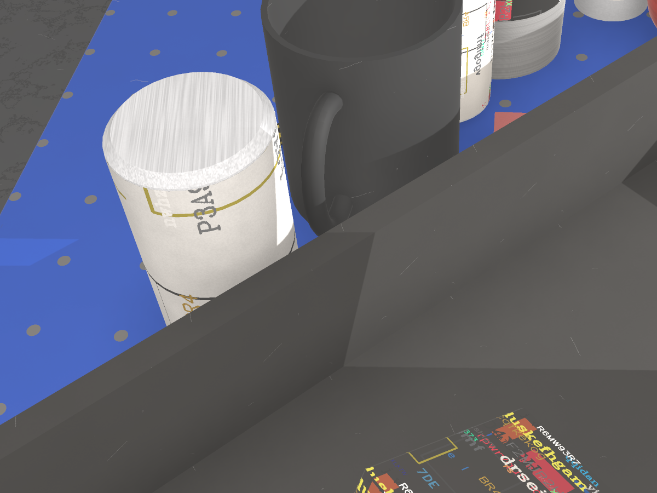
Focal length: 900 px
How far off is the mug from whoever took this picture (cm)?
38.4 centimetres
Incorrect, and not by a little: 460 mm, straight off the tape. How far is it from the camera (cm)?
46 centimetres
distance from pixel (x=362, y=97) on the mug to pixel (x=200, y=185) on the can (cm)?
11.8 centimetres
